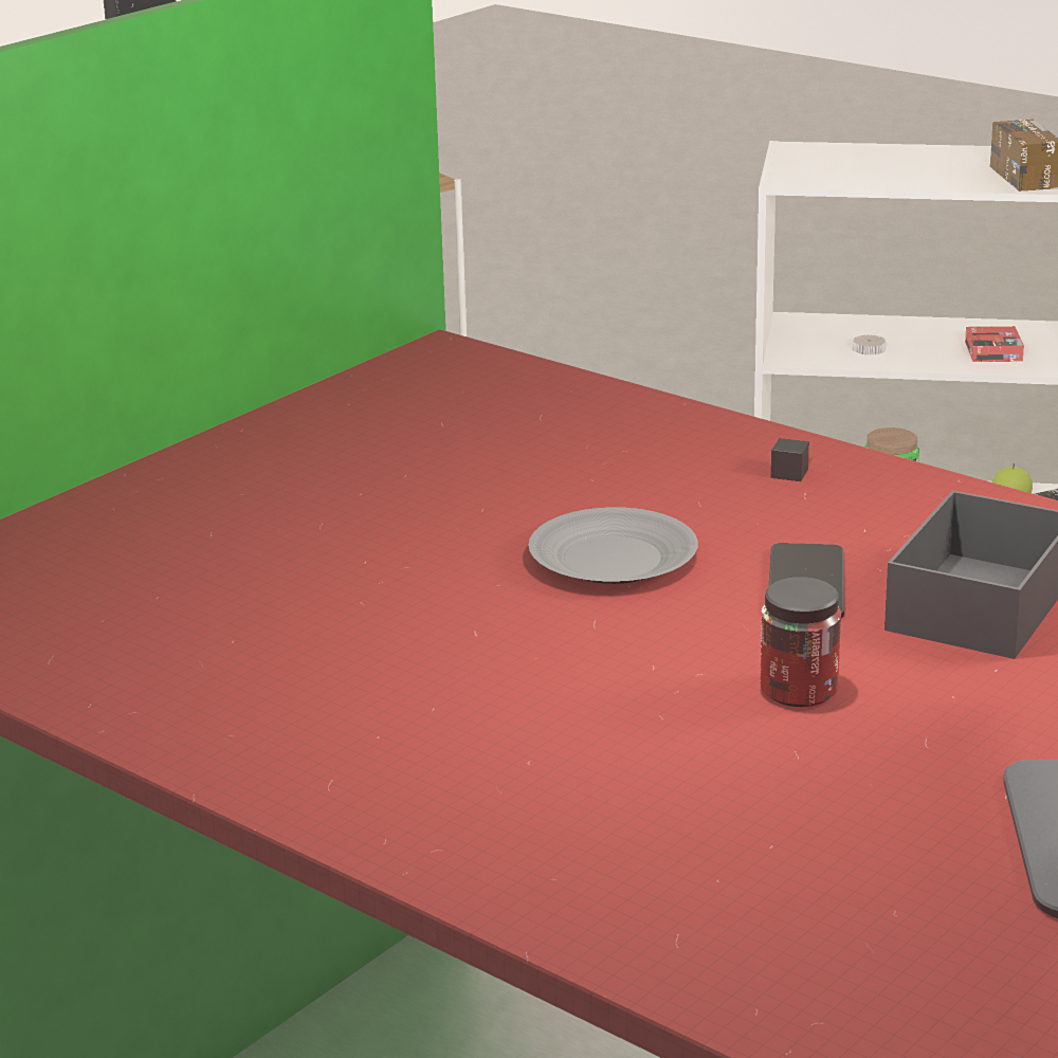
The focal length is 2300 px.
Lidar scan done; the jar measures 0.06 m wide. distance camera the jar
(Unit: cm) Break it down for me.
True size ~ 6.0 cm (your figure)
Endpoints: (760, 640), (839, 642)
Size in the image = sqrt((839 - 760)**2 + (642 - 640)**2) = 79 px
Depth = focal length * true size / size in the image = 2300 * 6.0 / 79 = 174.7 cm
